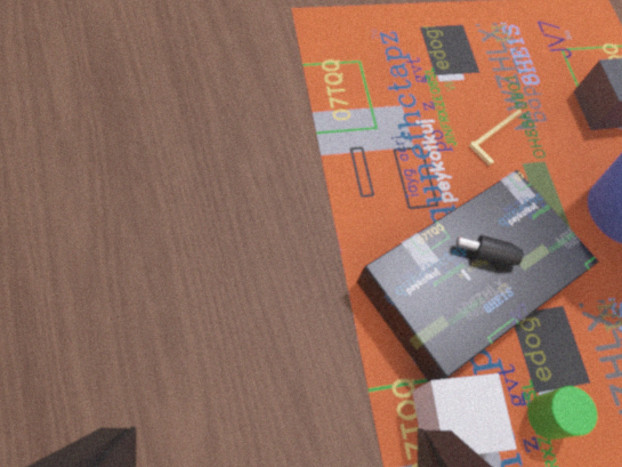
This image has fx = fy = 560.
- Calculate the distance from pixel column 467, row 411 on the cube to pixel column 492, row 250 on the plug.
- 78 millimeters.
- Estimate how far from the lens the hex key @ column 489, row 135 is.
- 347 millimeters.
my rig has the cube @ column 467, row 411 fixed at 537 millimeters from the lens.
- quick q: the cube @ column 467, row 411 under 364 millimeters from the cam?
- No.
